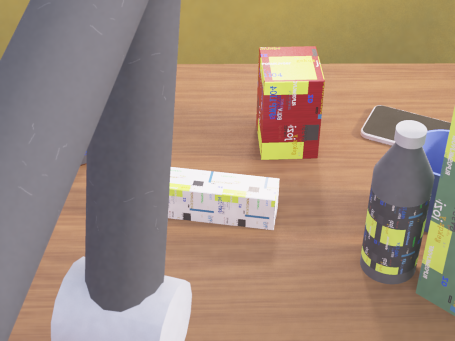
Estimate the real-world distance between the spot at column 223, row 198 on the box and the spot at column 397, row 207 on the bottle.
209mm
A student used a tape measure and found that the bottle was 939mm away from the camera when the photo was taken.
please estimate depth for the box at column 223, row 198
1063mm
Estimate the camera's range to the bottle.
939mm
